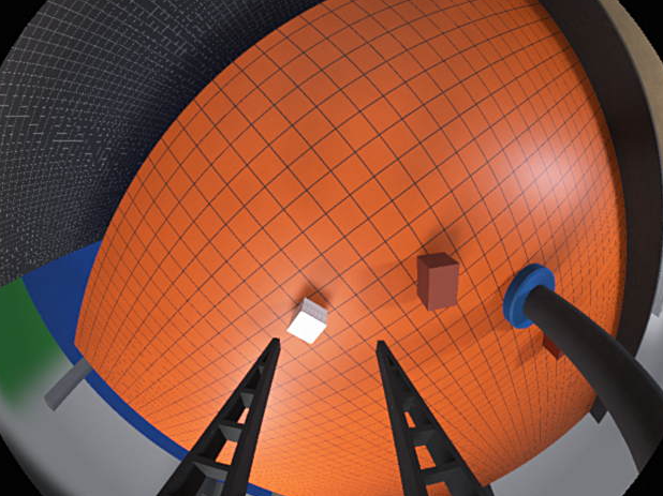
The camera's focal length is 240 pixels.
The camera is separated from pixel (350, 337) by 10 inches.
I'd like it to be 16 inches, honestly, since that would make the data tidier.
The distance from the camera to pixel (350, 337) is 10 inches.
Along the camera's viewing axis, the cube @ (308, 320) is 8 inches out.
